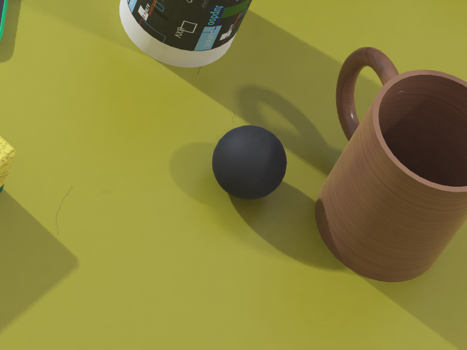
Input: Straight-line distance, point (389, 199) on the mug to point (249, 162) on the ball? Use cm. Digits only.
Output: 7.6
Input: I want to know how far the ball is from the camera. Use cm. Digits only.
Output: 96.7
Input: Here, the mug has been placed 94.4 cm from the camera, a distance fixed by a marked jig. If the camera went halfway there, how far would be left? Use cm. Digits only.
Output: 47.2
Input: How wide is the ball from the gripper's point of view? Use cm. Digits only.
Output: 3.7
